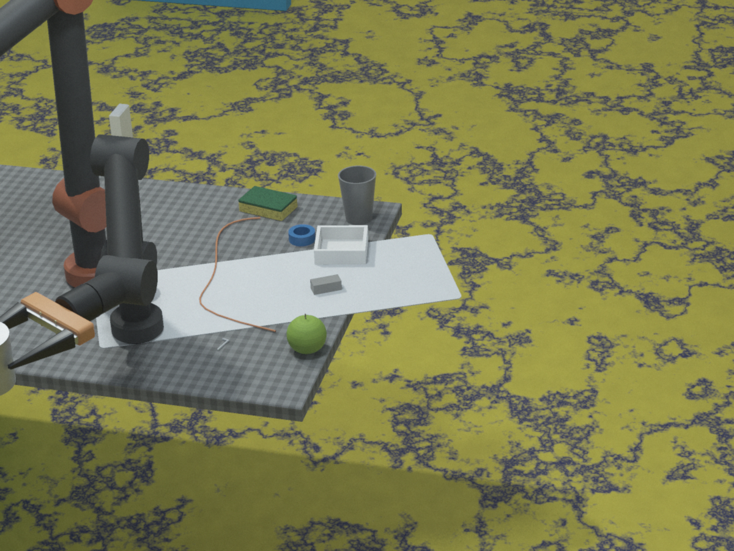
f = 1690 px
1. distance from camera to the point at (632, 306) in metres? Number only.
4.17
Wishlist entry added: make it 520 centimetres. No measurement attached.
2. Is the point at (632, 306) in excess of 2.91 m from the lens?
yes
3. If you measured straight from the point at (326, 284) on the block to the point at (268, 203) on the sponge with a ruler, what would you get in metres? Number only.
0.32
